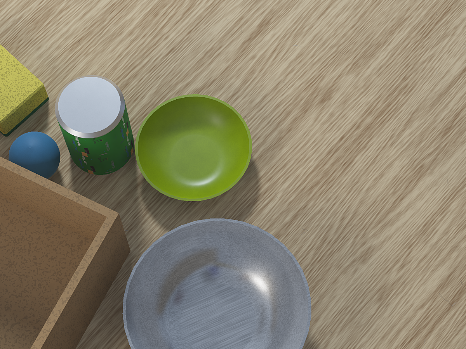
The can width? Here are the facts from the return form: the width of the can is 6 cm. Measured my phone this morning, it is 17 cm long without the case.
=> 6 cm
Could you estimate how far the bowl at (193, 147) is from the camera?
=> 106.7 cm
